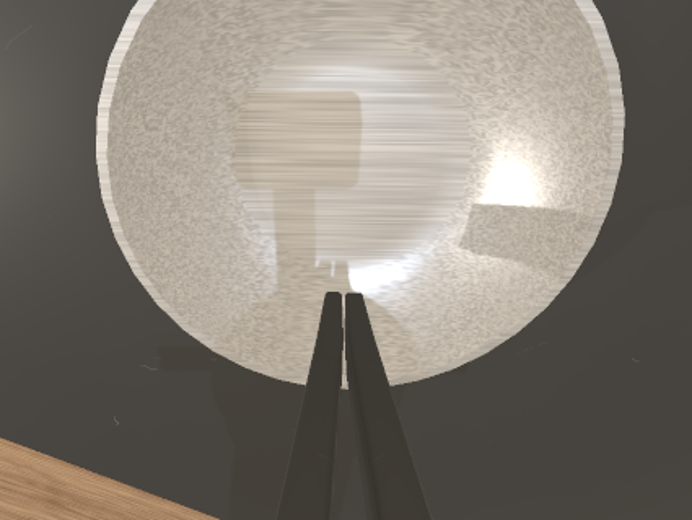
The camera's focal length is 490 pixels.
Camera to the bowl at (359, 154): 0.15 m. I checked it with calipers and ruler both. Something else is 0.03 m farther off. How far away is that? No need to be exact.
0.18 m.
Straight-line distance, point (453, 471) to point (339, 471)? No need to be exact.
0.05 m.
